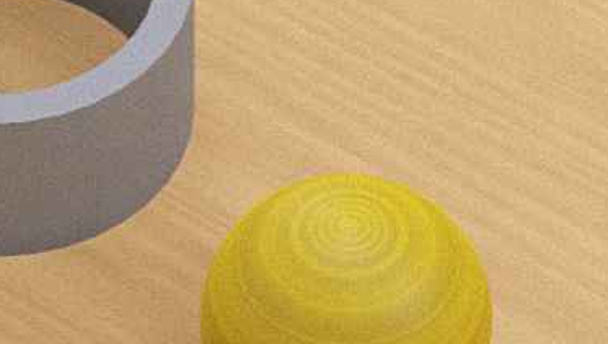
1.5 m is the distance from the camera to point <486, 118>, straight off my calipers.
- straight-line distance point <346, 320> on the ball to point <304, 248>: 0.02 m
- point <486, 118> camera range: 1.5 m
